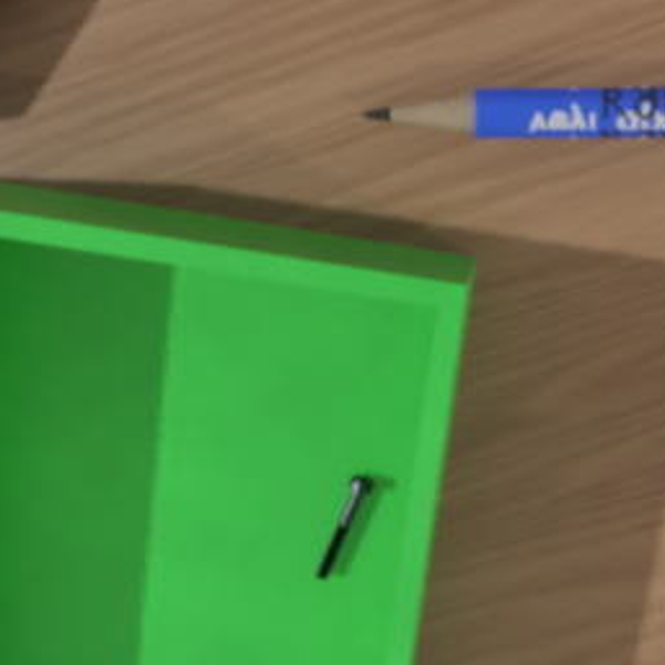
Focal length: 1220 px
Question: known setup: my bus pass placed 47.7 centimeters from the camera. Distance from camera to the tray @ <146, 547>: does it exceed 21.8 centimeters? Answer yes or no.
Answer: Yes.

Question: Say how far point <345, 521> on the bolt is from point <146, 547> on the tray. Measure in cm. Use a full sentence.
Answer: The direct distance between point <345, 521> on the bolt and point <146, 547> on the tray works out to 5 centimeters.

